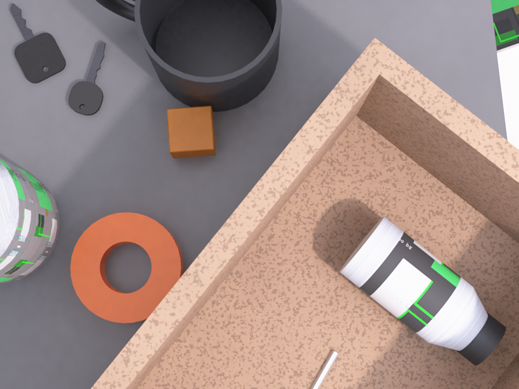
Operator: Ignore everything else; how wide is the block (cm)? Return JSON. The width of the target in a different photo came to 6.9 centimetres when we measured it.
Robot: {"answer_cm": 2.8}
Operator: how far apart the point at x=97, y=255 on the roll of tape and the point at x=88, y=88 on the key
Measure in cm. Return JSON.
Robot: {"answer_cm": 11}
